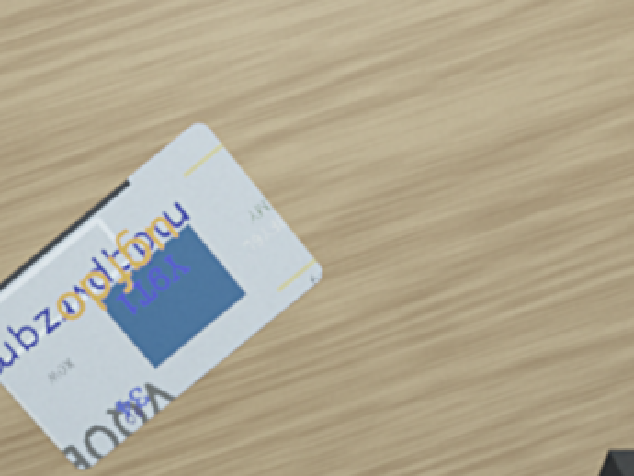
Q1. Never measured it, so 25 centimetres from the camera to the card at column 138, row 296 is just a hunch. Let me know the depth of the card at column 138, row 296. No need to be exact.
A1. 20 centimetres.

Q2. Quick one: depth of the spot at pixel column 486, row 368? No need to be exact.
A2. 22 centimetres.

